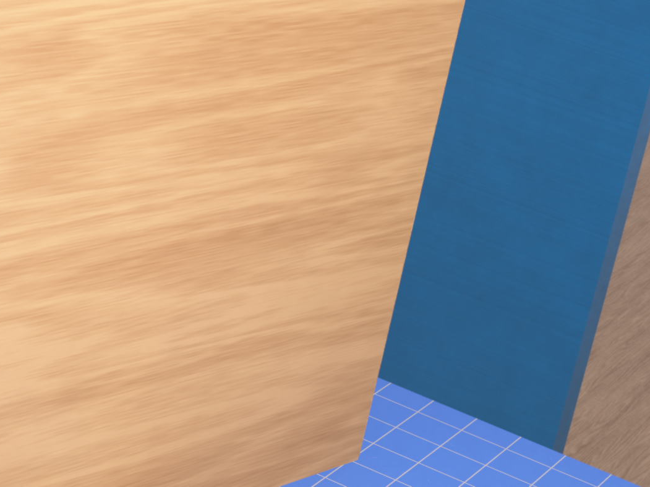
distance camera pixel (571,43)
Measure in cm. approximately 275 cm
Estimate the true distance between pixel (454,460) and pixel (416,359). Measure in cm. approximately 115 cm
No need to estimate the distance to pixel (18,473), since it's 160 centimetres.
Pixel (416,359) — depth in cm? approximately 322 cm
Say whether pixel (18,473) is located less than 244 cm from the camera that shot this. yes
